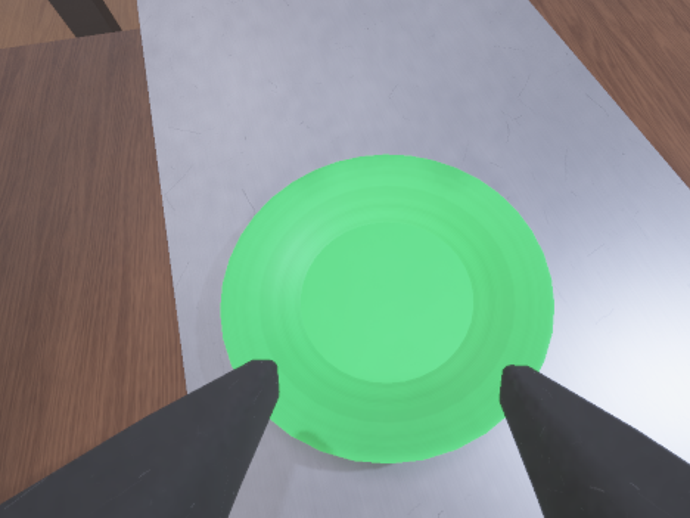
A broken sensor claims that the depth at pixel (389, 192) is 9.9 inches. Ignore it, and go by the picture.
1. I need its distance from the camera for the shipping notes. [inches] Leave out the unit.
10.2
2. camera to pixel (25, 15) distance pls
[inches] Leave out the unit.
74.7
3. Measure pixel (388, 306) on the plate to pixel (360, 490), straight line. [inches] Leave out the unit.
3.9
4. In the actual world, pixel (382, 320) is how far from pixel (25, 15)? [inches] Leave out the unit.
95.4
